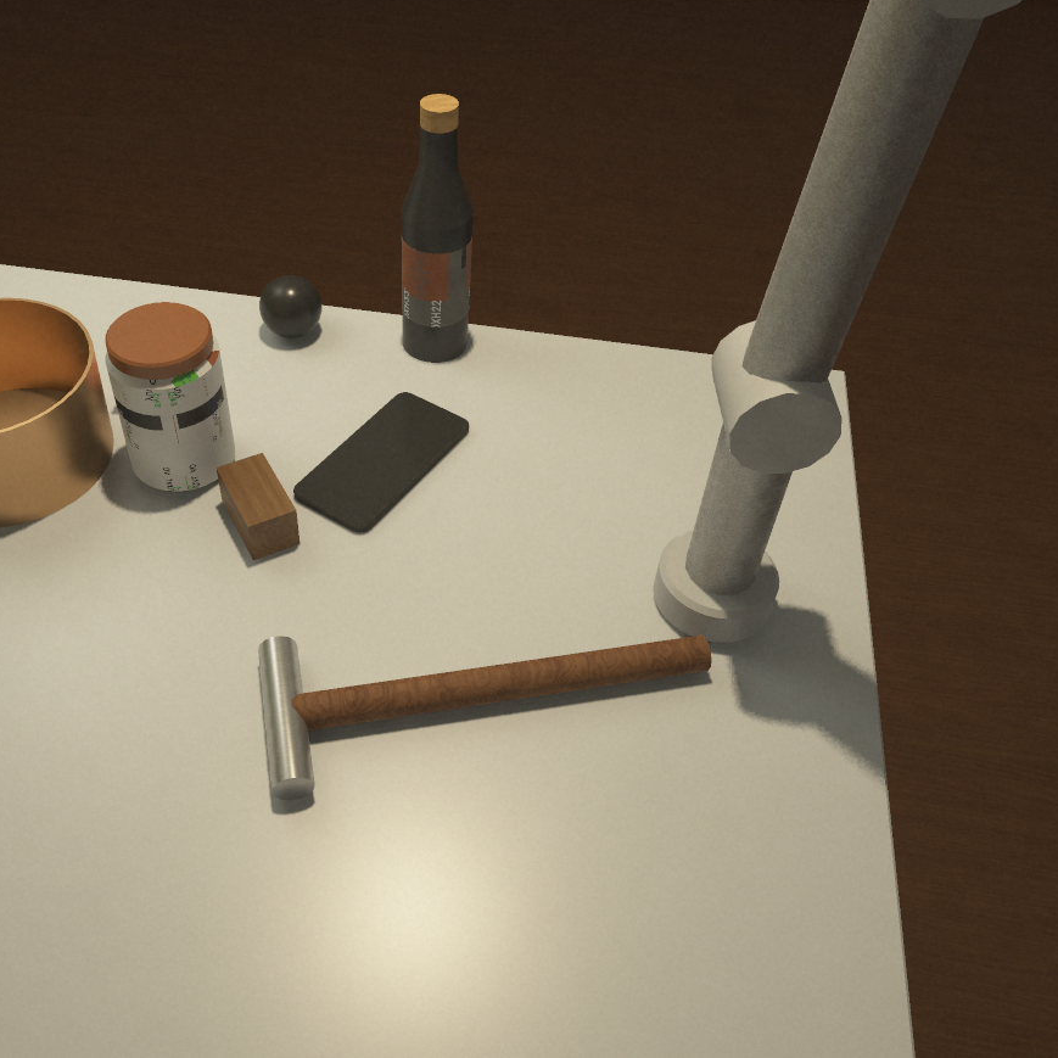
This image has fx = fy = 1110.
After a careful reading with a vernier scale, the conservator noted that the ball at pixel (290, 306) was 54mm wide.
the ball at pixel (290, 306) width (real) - 54mm
